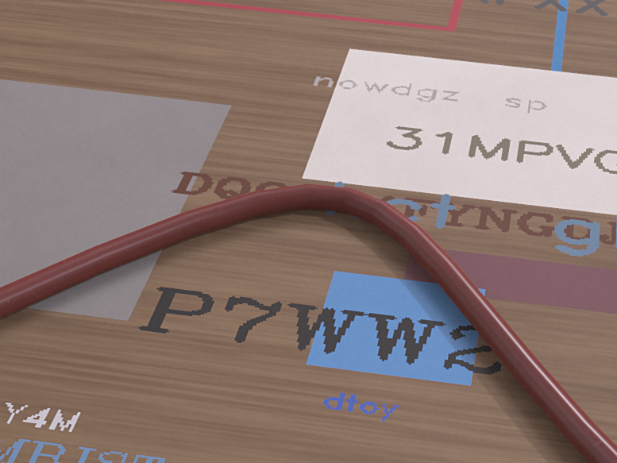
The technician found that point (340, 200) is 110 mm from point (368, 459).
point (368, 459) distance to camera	387 mm.
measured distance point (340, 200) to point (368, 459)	110 mm.
